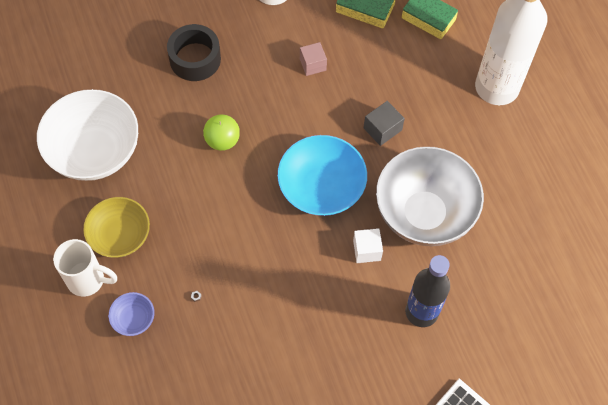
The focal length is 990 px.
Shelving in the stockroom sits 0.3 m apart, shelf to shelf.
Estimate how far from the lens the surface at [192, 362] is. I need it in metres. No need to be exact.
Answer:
1.7
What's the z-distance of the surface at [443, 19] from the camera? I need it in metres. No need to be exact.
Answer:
2
